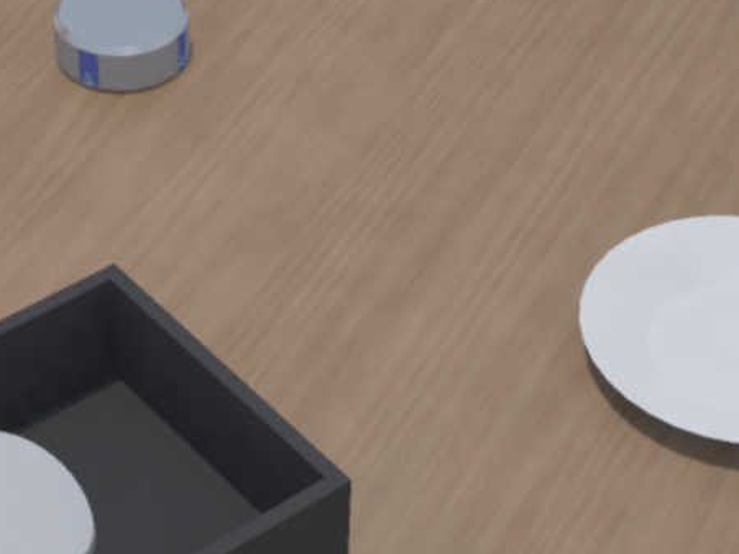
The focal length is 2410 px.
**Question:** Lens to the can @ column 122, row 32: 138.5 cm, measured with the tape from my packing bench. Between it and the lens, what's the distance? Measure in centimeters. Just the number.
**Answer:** 138.5

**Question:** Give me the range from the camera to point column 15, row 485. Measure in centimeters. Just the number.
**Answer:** 105.1

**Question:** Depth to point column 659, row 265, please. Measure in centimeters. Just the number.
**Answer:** 128.4

